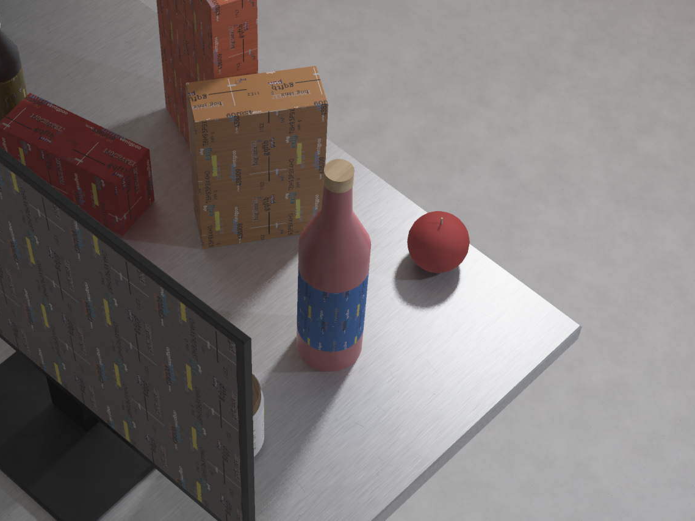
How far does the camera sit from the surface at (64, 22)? The depth is 1.89 m.
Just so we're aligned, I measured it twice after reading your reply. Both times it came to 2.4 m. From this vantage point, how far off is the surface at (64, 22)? That's given as 2.4 m.
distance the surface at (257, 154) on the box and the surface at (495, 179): It comes to 1.62 m.
